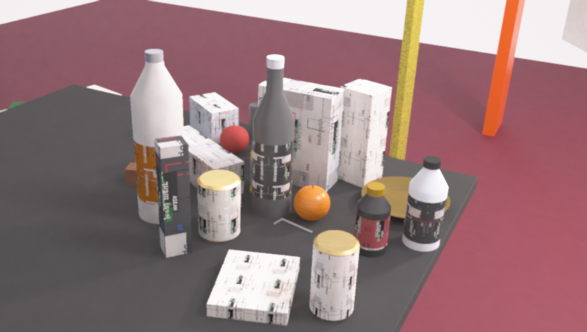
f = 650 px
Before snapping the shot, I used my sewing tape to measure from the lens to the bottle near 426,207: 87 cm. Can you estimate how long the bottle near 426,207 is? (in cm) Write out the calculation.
Depth ≈ 87.0 cm (from the question)
Endpoints: (419, 250), (433, 155)
Apparent span = √((433 − 419)² + (250 − 155)²) = 96 px
Physical span = depth × apparent span ÷ focal length = 87.0 × 96 ÷ 650 = 12.8 cm
